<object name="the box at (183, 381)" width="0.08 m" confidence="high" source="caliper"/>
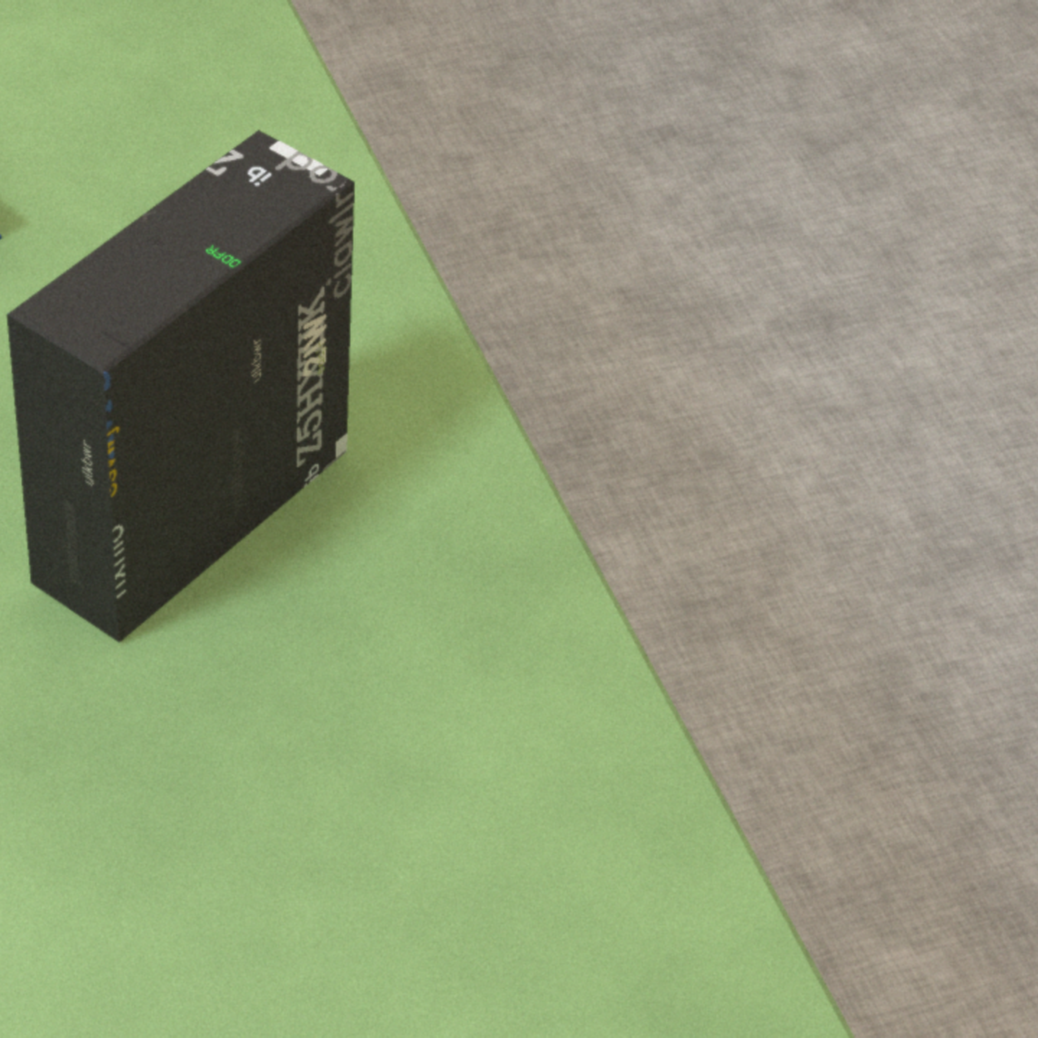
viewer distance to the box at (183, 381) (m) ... 0.5
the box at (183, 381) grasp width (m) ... 0.08
